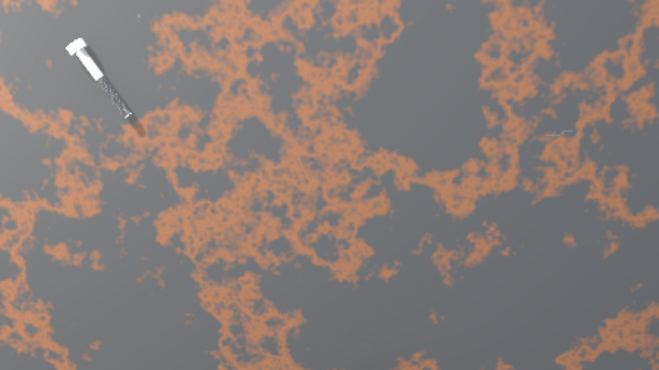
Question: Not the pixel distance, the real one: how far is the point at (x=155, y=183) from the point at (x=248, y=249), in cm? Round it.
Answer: Straight line: 4 centimeters.

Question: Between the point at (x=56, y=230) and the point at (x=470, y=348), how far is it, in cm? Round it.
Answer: It comes to 15 centimeters.

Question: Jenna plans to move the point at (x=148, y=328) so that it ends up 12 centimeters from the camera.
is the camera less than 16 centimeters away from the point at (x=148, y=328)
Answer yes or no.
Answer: no

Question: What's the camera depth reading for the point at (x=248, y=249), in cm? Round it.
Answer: It's 20 centimeters away.

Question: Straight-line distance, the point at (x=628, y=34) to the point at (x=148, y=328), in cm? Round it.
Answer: My estimate is 19 centimeters.

